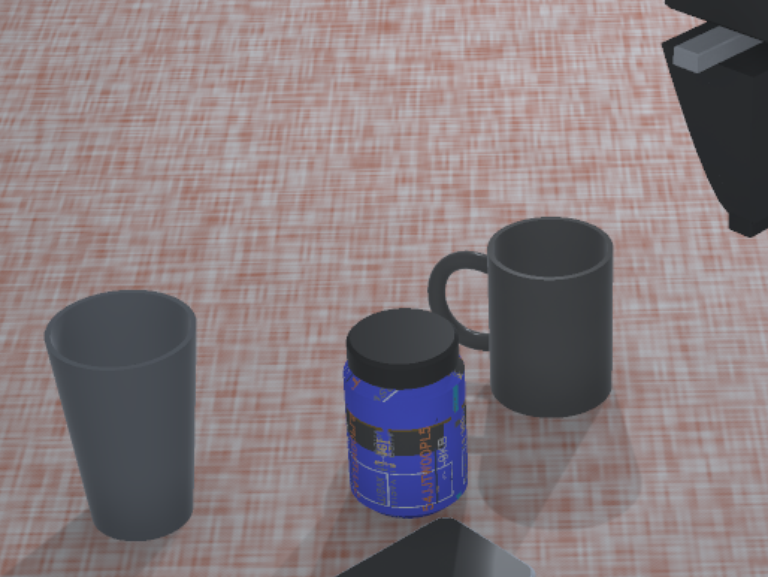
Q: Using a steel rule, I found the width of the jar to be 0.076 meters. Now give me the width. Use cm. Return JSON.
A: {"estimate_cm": 7.6}
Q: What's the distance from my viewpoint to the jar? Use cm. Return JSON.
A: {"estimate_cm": 145.6}
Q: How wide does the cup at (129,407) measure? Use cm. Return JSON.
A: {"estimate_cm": 8.1}
